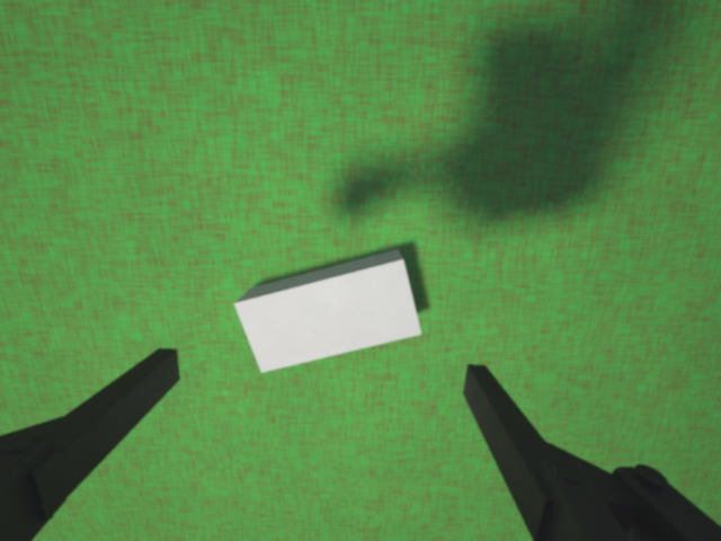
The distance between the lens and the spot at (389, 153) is 22.1 cm.
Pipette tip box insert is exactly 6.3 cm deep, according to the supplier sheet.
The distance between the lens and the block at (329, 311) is 21.6 cm.
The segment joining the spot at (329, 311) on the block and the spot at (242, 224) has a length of 9.2 cm.
